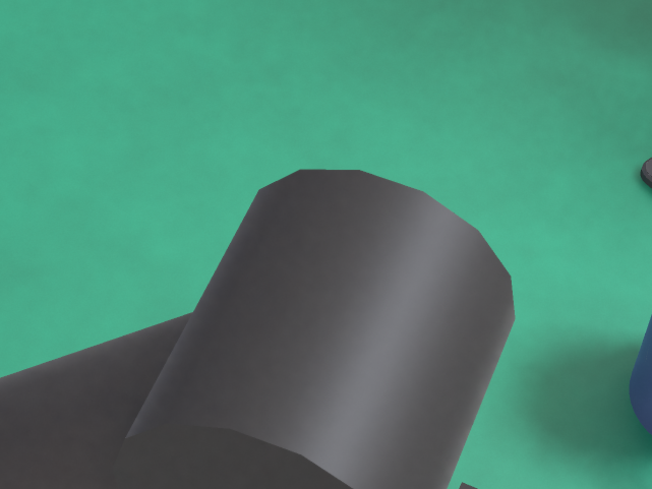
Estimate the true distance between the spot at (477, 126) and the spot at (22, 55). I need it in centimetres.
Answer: From the spot at (477, 126) to the spot at (22, 55) it is 28.9 cm.
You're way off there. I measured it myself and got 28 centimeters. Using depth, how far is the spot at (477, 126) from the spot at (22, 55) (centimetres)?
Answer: Going straight from the spot at (477, 126) to the spot at (22, 55) covers 28 cm.
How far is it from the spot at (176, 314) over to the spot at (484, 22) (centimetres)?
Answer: The Euclidean distance from the spot at (176, 314) to the spot at (484, 22) measures 29.9 cm.
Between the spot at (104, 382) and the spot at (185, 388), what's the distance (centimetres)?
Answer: Between the spot at (104, 382) and the spot at (185, 388), the distance is 5.8 cm.
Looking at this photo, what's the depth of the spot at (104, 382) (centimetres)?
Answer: The distance between the lens and the spot at (104, 382) is 52 cm.
